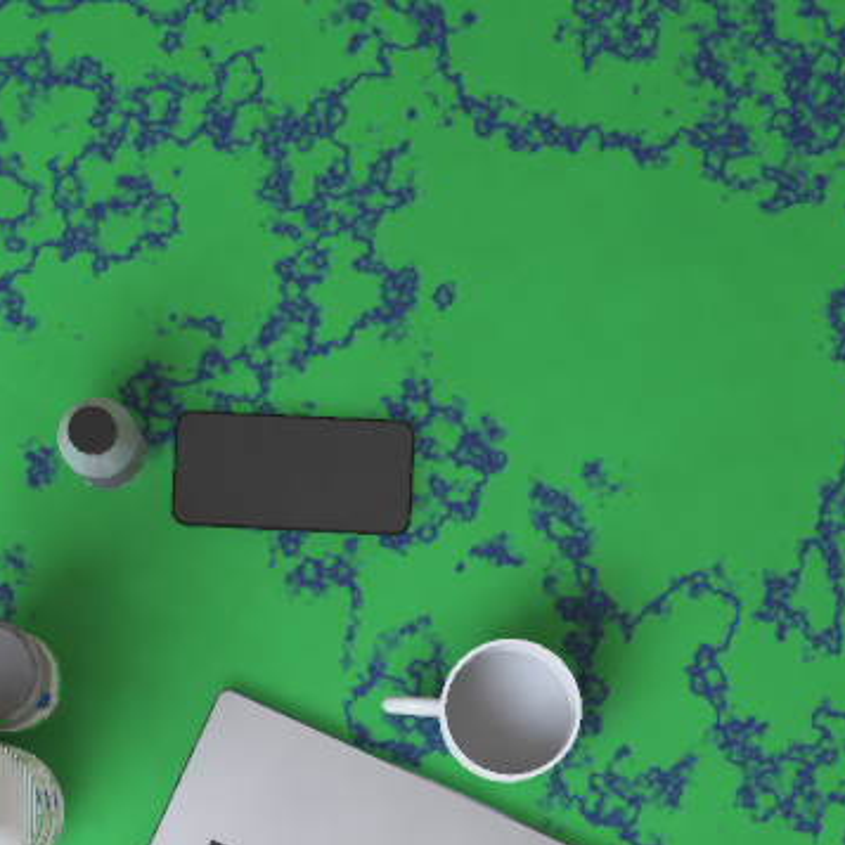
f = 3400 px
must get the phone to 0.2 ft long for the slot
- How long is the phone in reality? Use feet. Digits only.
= 0.5
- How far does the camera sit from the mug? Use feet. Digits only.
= 7.2
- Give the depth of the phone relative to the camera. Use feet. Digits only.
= 7.2
